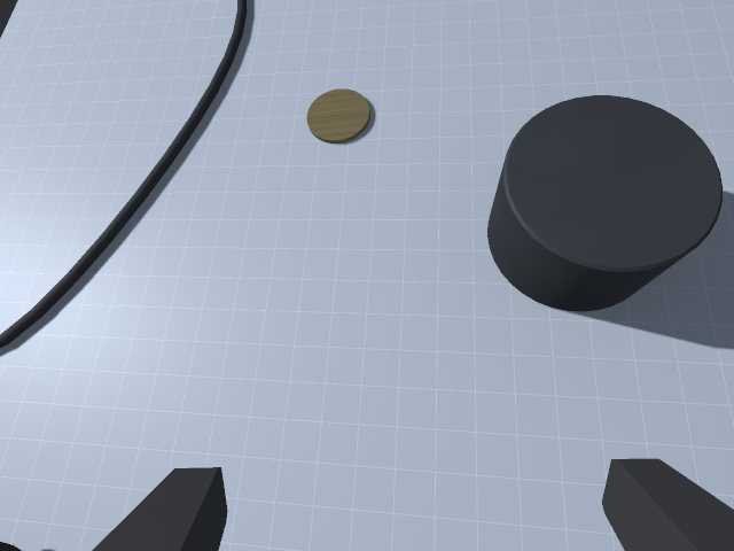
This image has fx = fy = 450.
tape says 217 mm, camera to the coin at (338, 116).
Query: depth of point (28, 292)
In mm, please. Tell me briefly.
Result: The distance between the lens and point (28, 292) is 207 mm.
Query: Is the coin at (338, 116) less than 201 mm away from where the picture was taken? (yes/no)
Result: No
